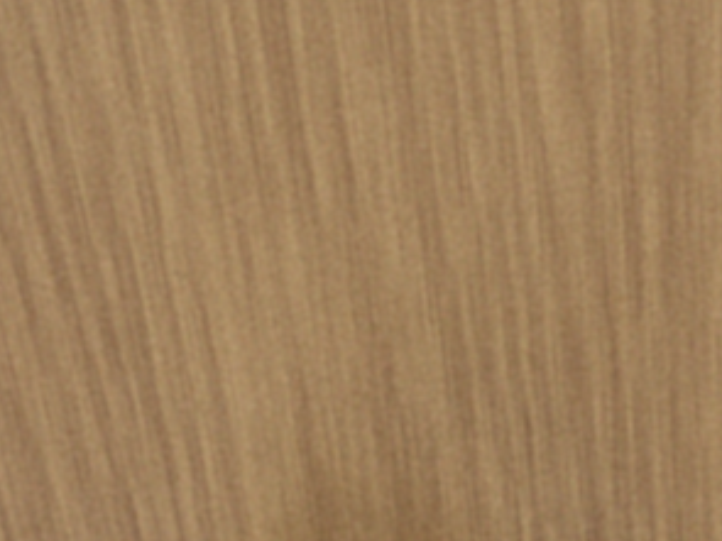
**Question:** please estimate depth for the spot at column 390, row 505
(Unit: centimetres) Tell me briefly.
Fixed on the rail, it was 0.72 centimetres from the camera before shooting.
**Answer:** It looks closer to 15.4 centimetres, so I'd double-check that 0.72 centimetres.

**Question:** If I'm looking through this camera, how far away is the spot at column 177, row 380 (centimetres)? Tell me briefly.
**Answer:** Looks like 15.1 centimetres.

